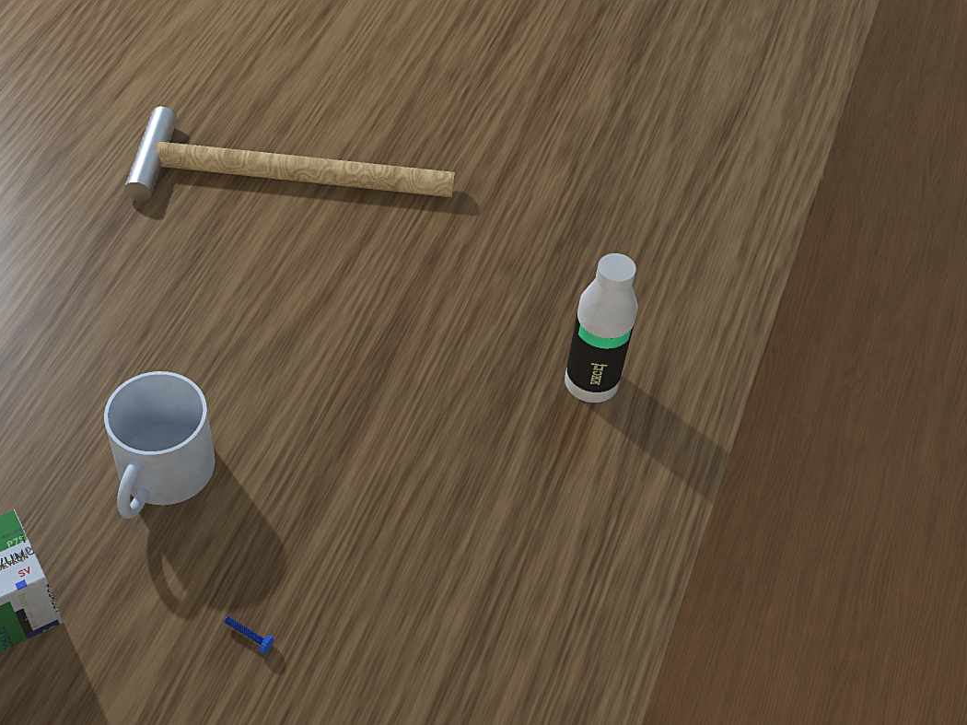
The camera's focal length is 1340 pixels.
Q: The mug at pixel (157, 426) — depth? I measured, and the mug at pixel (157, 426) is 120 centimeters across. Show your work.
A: 120 centimeters can't be right, so I'll go by the picture.
Real span ≈ 7.9 cm
Endpoints: (111, 449), (210, 434)
Span in the image = √((210 − 111)² + (449 − 434)²) = 100 px
Depth = focal length × real span ÷ span in the image = 1340 × 7.9 ÷ 100 = 105.9 cm
